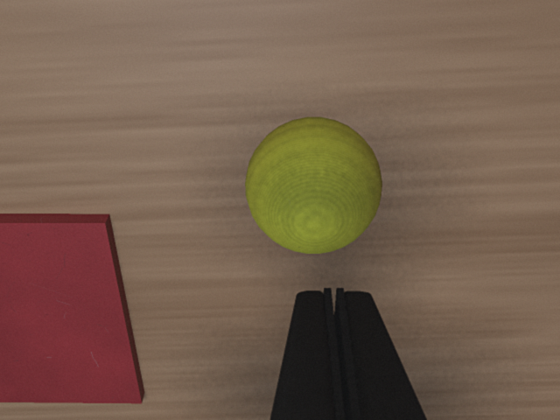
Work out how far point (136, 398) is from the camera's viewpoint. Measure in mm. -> 264
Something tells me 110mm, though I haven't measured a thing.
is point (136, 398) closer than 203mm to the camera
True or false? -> False.
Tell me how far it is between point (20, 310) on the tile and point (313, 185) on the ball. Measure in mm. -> 143
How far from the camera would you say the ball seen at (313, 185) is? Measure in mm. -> 163
